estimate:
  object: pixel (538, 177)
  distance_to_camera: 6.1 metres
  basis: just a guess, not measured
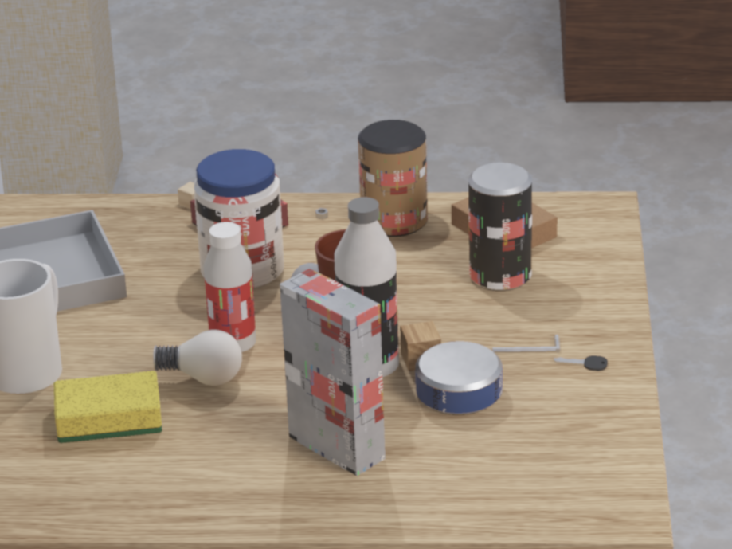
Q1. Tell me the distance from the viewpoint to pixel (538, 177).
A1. 4.6 metres

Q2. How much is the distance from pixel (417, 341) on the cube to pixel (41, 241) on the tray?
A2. 0.49 metres

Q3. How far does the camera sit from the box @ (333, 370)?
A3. 2.16 metres

